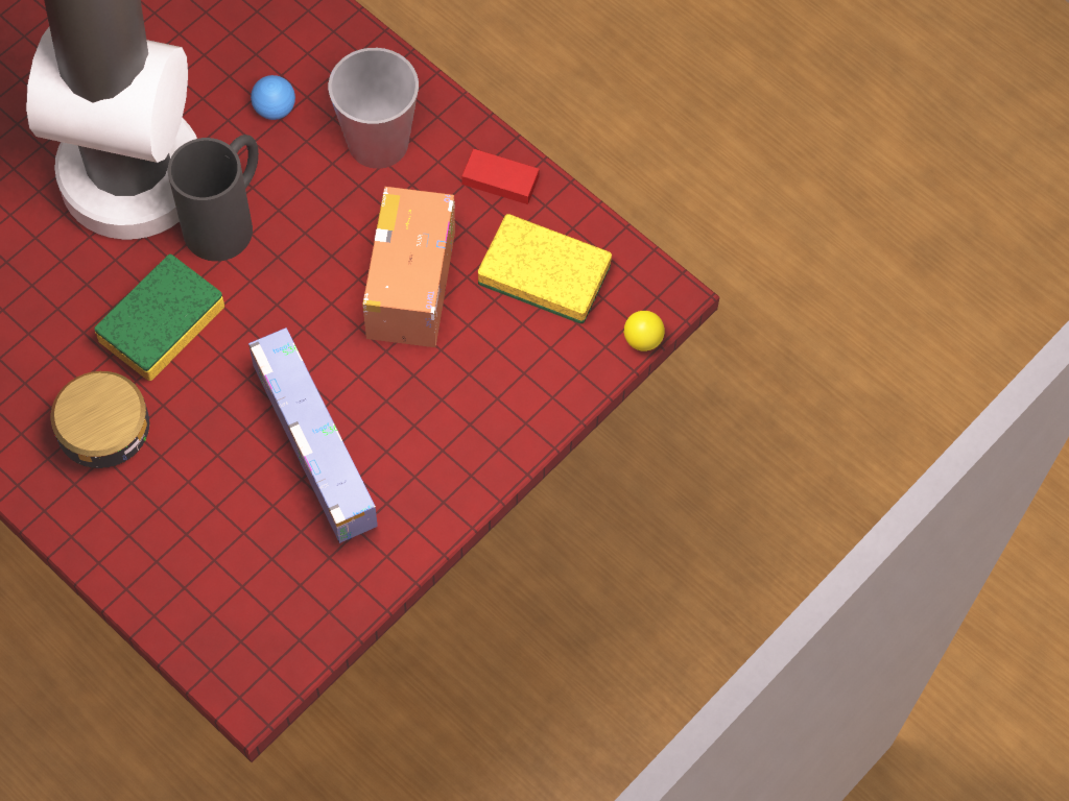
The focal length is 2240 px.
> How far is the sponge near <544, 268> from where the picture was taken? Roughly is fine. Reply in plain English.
Somewhere near 7 ft.
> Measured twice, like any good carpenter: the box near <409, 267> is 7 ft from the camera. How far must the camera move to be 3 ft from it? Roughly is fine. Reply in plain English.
That comes to 4 ft.
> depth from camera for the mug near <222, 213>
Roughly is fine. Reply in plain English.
7 ft.
